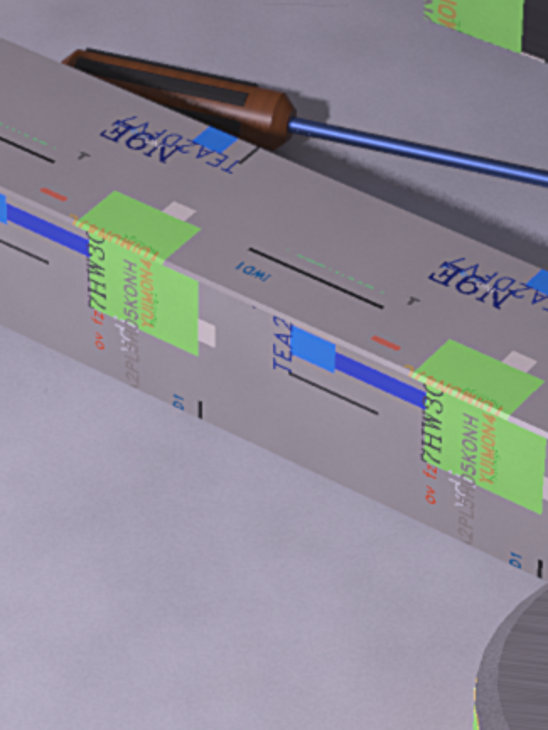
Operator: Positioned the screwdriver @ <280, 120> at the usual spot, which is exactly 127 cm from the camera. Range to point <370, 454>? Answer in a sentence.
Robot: It's 115 cm away.
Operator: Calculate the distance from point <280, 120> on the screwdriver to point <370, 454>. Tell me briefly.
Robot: Straight line: 16 cm.
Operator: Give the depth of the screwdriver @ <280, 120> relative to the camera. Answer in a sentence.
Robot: It's 127 cm away.
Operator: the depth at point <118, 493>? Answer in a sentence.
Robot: The depth is 116 cm.
